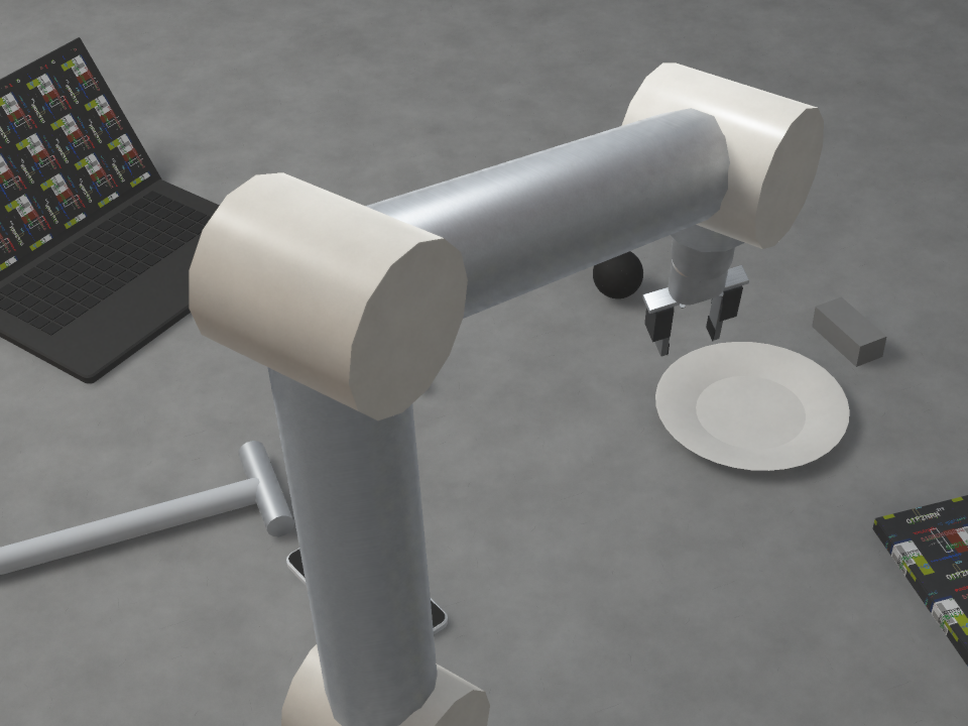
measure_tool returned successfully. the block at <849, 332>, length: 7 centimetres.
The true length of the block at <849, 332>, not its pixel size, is 7 centimetres.
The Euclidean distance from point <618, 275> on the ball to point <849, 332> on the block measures 21 centimetres.
